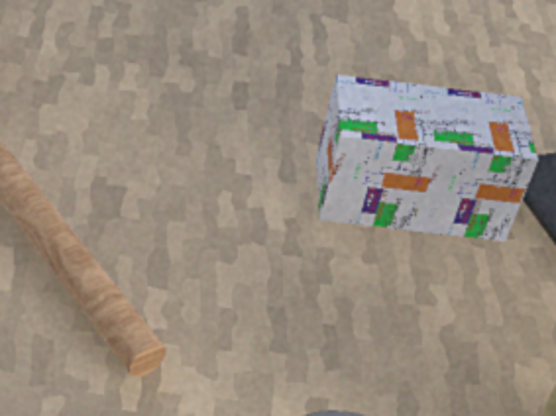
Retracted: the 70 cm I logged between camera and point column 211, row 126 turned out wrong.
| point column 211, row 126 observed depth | 86.3 cm. |
